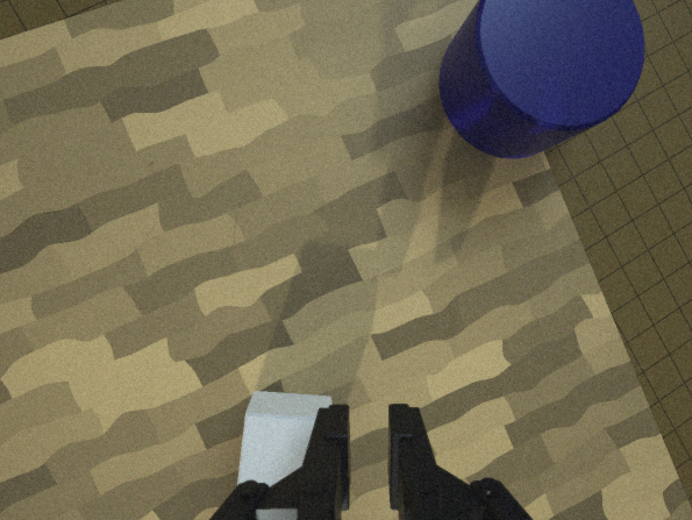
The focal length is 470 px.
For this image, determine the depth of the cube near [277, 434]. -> 15.4 cm
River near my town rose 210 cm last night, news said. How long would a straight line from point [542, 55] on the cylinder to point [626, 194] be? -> 8.5 cm
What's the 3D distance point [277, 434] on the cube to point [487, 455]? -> 9.1 cm
